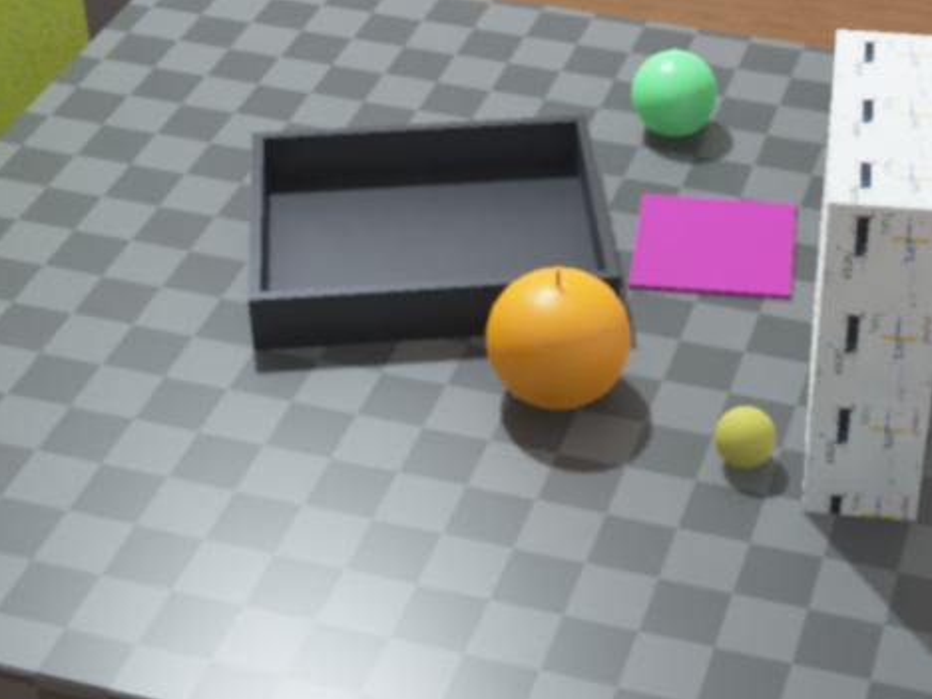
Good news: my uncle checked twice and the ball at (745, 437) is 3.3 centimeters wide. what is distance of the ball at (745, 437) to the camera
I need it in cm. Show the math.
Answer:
Actual span = 3.3 cm (your figure)
Edges: (715, 437), (775, 437)
Span in the image = 775 - 715 = 60 px
Focal length ≈ 2150 px
Depth = focal length · actual span / span in the image = 2150 · 3.3 / 60 = 118.2 cm
